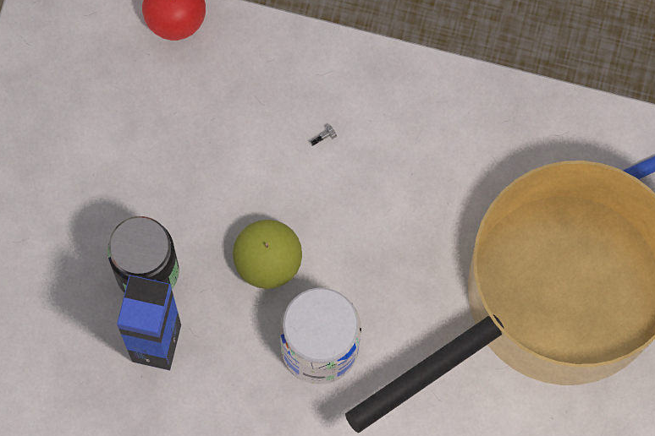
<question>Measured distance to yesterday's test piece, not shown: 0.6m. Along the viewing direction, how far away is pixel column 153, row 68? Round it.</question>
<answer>2.3m.</answer>
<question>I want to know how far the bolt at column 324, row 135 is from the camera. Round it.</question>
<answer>2.2m.</answer>
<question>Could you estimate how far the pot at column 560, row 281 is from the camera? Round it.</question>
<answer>2.2m.</answer>
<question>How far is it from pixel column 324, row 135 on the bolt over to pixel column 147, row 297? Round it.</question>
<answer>0.3m.</answer>
